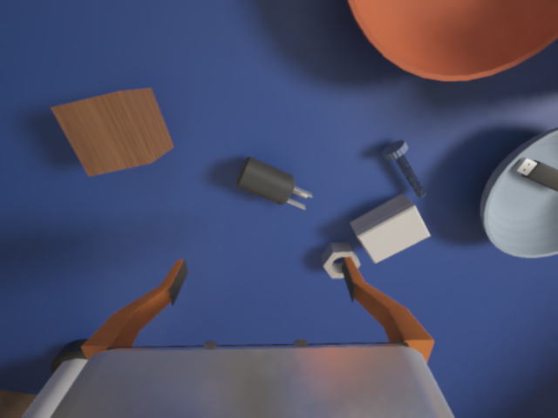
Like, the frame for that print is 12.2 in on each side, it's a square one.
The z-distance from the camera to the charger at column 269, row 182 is 8.6 in.
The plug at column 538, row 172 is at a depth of 9.2 in.
